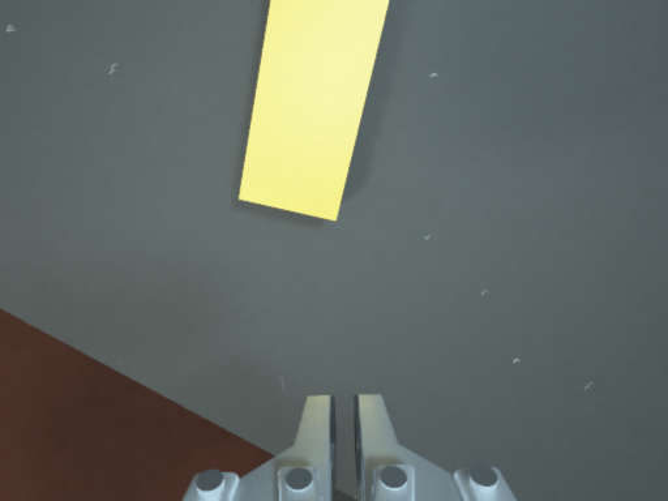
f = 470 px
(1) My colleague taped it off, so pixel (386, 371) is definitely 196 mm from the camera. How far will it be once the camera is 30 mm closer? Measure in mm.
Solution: 166 mm
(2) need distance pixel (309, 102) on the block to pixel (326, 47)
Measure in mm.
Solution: roughly 16 mm
